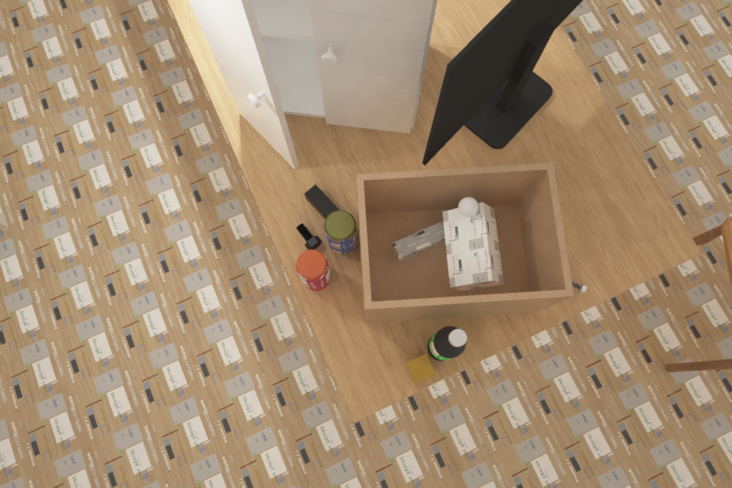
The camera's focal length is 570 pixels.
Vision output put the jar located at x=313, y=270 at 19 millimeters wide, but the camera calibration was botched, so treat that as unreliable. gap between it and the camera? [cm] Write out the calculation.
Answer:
Real size ≈ 6.0 cm
Edge pixels: (300, 277), (327, 263)
Size in pixels = sqrt((327 - 300)^2 + (277 - 263)^2) = 30 px
Distance = focal length * real size / size in pixels = 570 * 6.0 / 30 = 114.0 cm
